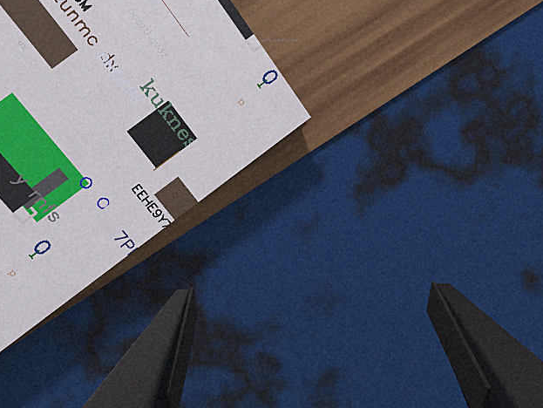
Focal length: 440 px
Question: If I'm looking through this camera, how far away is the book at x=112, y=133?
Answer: 0.144 meters

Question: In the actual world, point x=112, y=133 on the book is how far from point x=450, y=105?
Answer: 0.126 meters

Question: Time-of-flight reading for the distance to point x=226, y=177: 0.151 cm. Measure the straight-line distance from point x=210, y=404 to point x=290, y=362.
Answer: 0.036 meters

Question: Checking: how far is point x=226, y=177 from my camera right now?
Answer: I think there's been a mix-up: it looks like 0.151 meters, not 0.151 cm.

